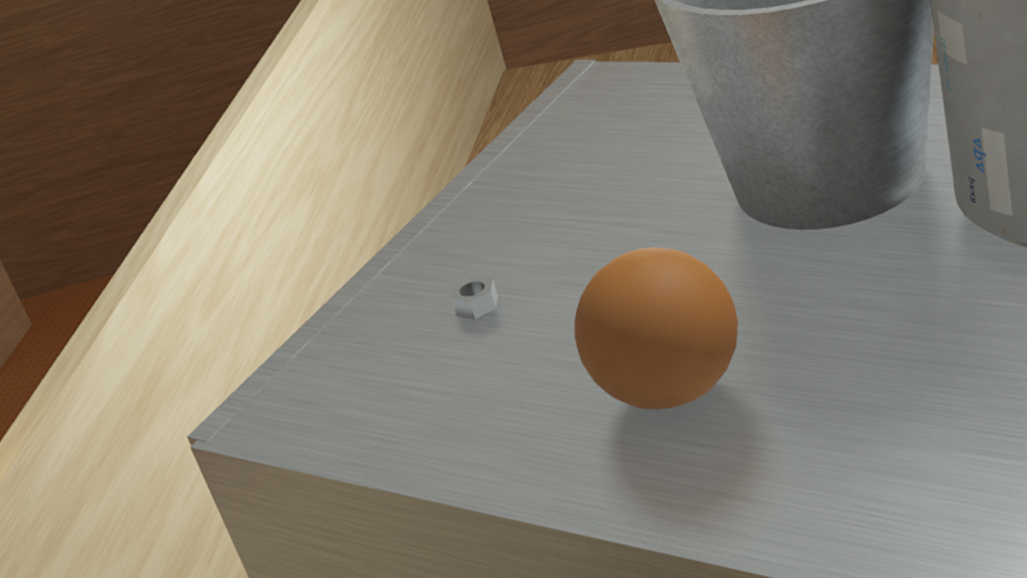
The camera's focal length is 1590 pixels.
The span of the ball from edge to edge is 4.2 cm.
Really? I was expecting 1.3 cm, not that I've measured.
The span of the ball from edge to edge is 4.2 cm.
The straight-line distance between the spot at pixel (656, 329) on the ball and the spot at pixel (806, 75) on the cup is 9.5 cm.
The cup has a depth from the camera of 44.1 cm.
